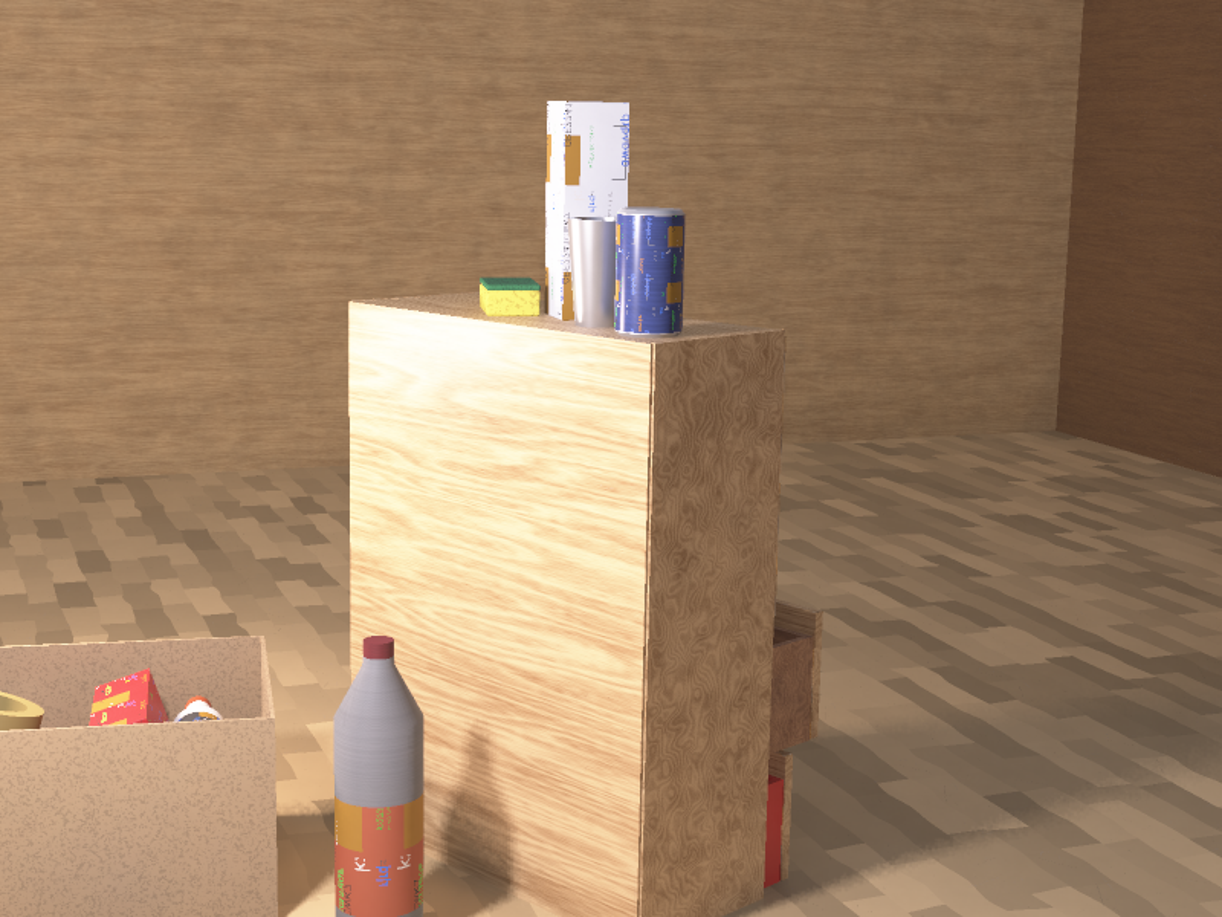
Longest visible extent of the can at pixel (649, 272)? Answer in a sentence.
I make the can at pixel (649, 272) about 0.12 m.

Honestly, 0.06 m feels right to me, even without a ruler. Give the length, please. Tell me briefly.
Looks like 0.12 m.

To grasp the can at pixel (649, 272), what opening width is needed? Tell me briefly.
Around 0.06 m, I'd say.

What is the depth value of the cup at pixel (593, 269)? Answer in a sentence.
I'd estimate 1.84 m.

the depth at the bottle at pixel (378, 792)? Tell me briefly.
Looks like 1.79 m.

